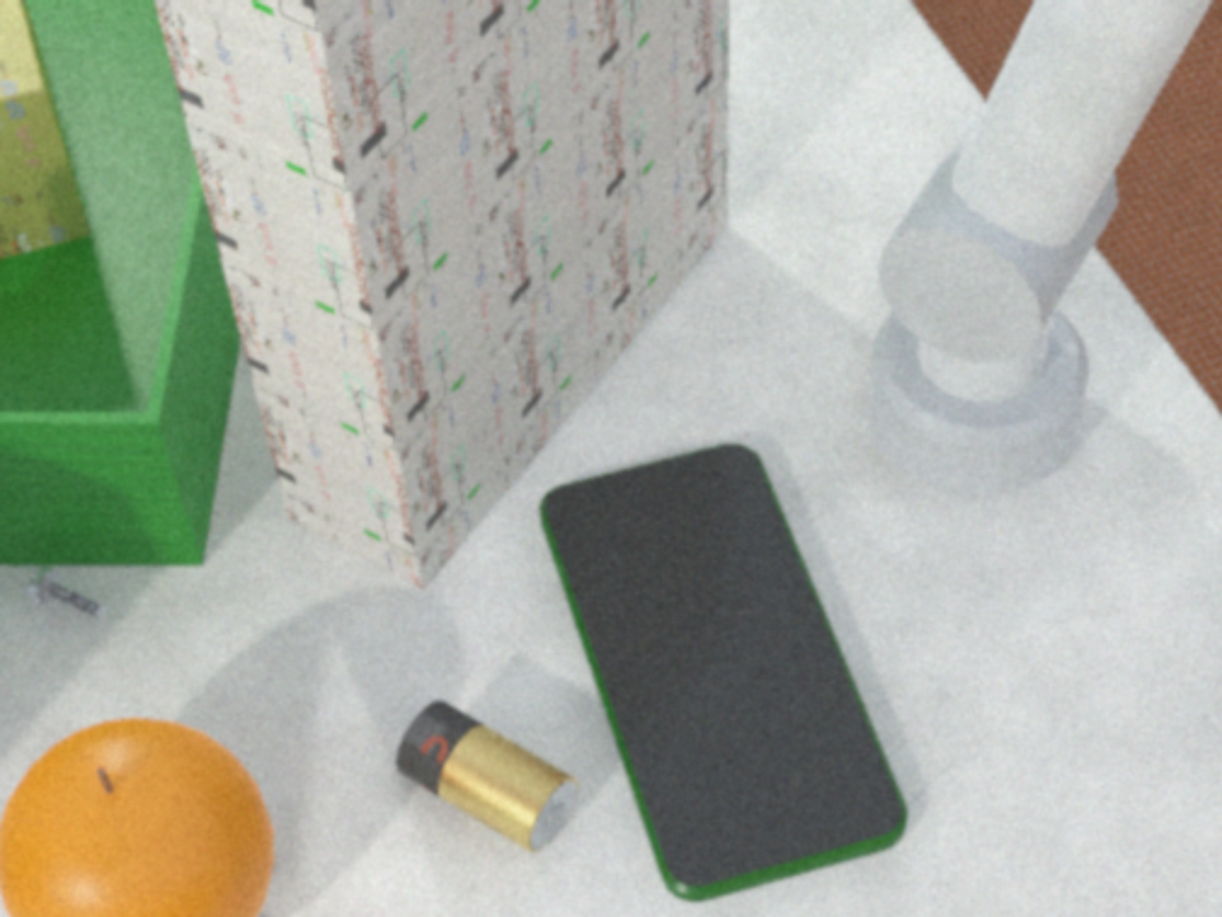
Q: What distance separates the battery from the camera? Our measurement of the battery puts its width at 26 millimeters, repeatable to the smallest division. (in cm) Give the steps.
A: True span = 2.6 cm (as stated)
Opposite edges: (464, 812), (507, 739)
Apparent span = √((507 - 464)² + (812 - 739)²) = 85 px
Focal length ≈ 2300 px
Distance from the camera = focal length · true span / apparent span = 2300 · 2.6 / 85 = 70.4 cm
